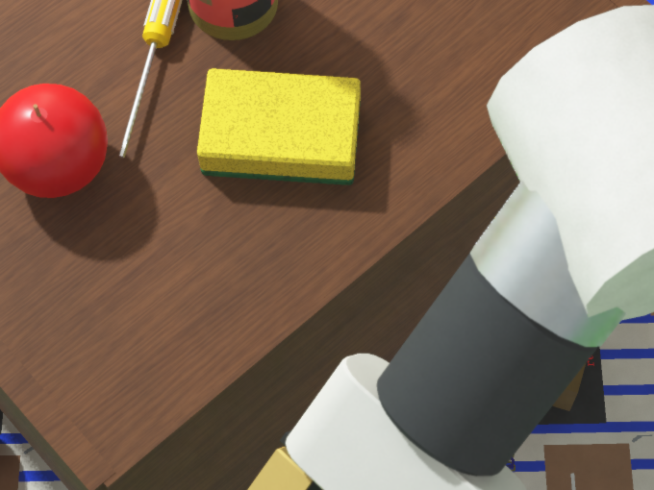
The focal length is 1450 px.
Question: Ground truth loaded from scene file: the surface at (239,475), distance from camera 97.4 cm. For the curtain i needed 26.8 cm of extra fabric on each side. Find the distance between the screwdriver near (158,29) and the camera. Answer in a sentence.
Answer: It's 89.6 cm away.

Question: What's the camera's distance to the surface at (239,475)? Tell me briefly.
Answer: 97.4 cm, going by the figure you gave.

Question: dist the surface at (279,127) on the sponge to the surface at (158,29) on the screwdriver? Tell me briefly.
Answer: Straight line: 10.7 cm.

